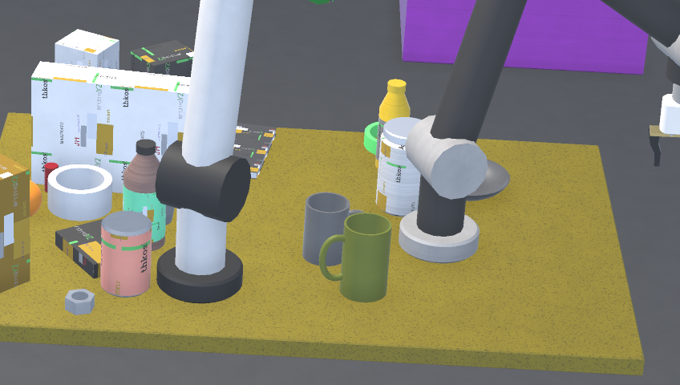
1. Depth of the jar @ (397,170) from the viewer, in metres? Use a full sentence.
Measured from the camera, the jar @ (397,170) is 3.69 meters away.
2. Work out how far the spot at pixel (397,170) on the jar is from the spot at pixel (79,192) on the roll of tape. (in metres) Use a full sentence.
Measured in 3D, the distance from the spot at pixel (397,170) on the jar to the spot at pixel (79,192) on the roll of tape is 0.5 meters.
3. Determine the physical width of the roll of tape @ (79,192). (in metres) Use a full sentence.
The width of the roll of tape @ (79,192) is 0.1 meters.
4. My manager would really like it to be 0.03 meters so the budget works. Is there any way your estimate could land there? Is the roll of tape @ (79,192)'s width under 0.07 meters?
no
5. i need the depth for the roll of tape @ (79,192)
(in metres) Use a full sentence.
The depth of the roll of tape @ (79,192) is 3.64 meters.
